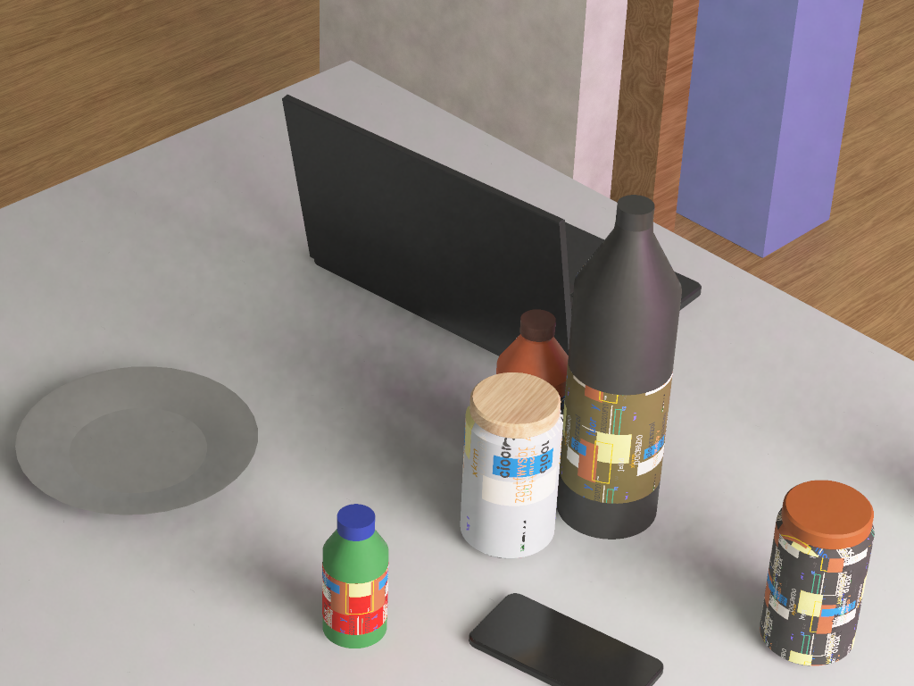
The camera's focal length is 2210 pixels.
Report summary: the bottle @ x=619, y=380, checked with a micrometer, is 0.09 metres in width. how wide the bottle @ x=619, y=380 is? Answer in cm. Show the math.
Physical span ≈ 9.0 cm, as given
Answer: 9.0 cm
